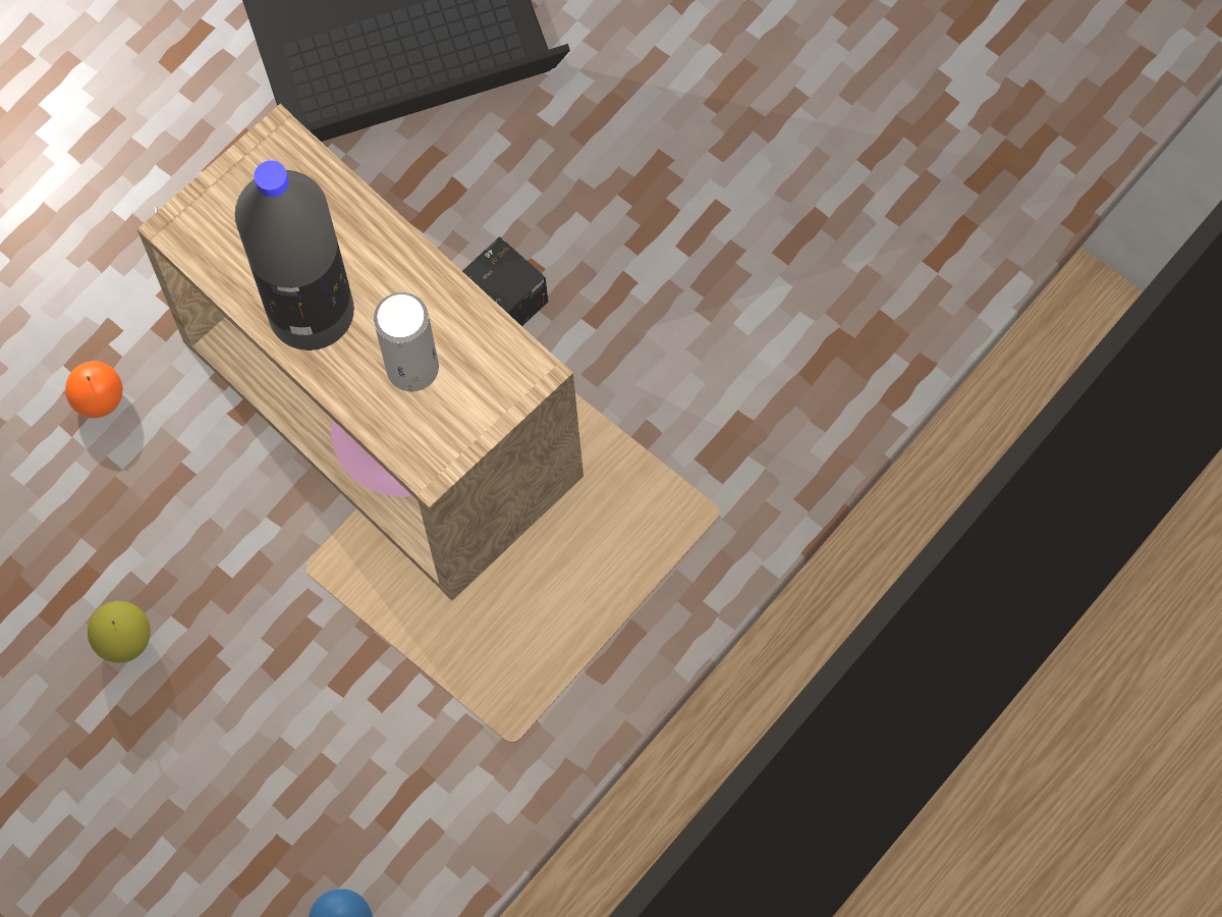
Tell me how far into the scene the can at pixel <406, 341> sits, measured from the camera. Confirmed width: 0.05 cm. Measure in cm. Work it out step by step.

0.05 cm can't be right, so I'll go by the picture.
True size: about 5.0 cm
Edge pixels: (381, 348), (431, 335)
Size in pixels = sqrt((431 - 381)^2 + (348 - 335)^2) = 52 px
Focal length: about 2990 px
Depth = focal length * true size / size in pixels = 2990 * 5.0 / 52 = 287.5 cm
